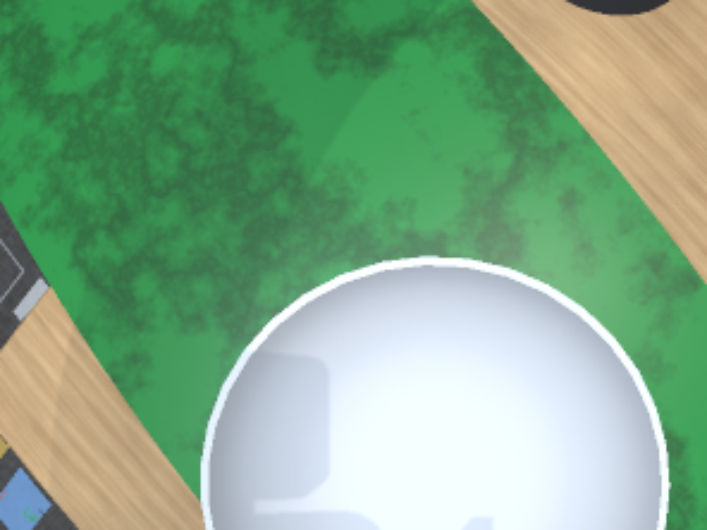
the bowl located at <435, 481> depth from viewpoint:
0.276 meters
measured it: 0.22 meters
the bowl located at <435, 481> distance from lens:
0.22 meters
